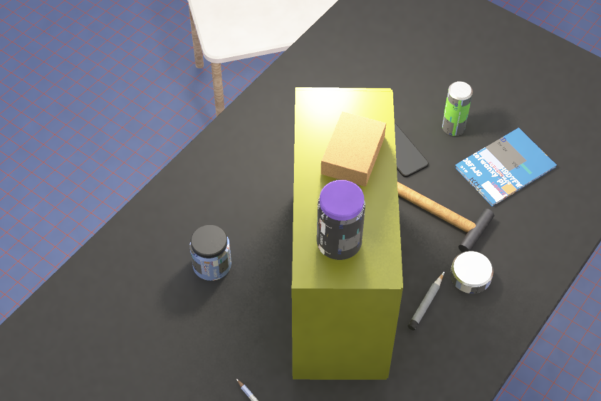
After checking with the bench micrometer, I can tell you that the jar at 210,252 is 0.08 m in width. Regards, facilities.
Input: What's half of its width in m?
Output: It works out to 0.04 m.
